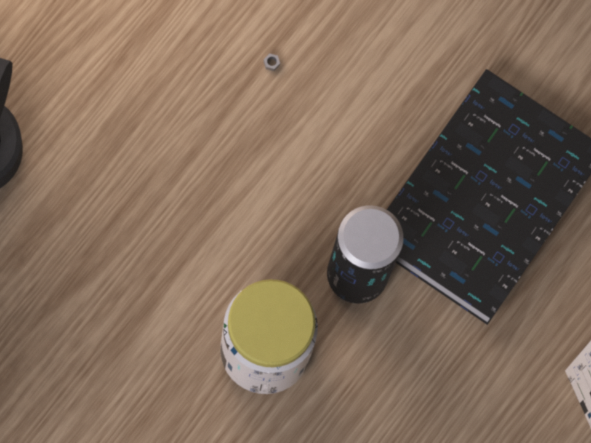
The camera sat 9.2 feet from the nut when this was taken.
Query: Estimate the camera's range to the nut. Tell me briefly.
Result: I'll go with the given 9.2 feet.
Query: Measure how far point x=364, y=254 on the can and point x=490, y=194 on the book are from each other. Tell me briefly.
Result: 0.8 feet
